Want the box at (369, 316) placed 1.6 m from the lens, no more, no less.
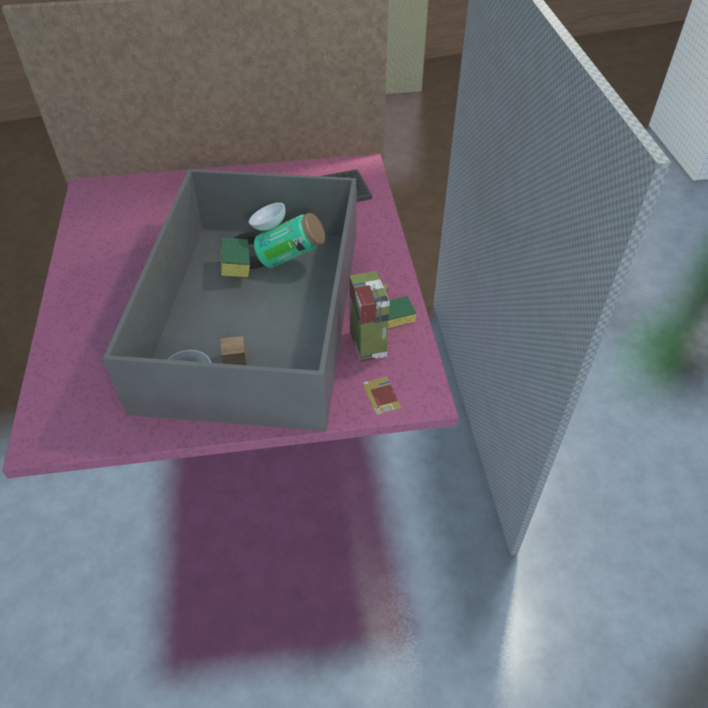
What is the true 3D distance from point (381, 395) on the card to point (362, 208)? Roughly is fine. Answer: It comes to 0.6 m.
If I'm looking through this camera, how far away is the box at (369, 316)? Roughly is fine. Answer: 1.4 m, roughly.
